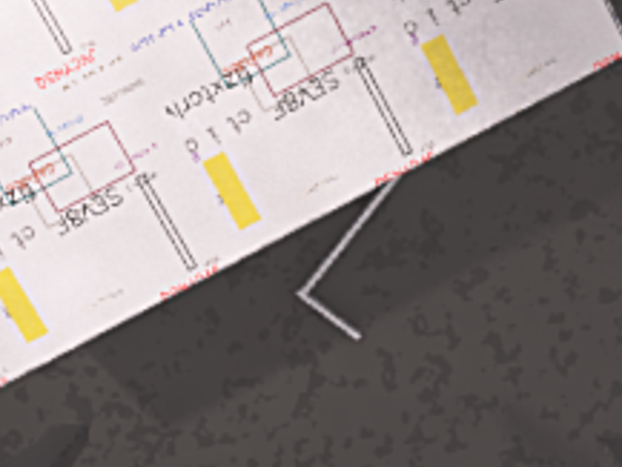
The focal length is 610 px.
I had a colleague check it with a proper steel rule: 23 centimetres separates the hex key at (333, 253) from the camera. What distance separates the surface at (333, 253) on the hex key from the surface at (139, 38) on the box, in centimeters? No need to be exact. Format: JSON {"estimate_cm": 12}
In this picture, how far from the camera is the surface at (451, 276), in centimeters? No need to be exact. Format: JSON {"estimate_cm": 23}
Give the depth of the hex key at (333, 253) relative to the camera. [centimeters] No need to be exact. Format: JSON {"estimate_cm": 23}
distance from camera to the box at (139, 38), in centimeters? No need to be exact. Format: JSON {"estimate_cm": 13}
